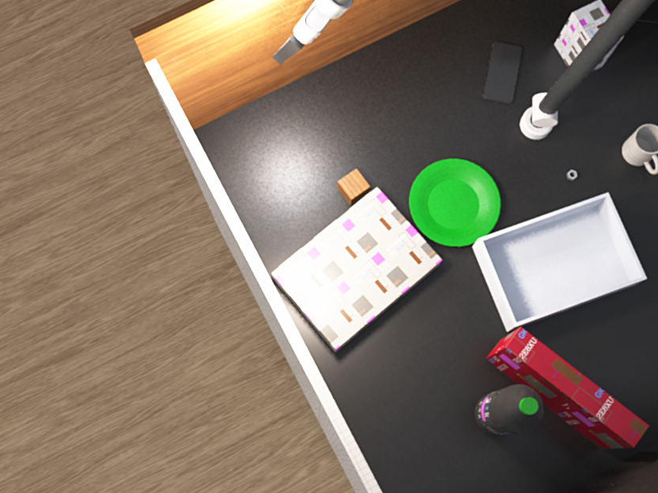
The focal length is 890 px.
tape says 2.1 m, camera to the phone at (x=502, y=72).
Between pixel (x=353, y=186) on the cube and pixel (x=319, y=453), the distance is 1.1 m.
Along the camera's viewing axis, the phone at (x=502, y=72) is 2.1 m out.
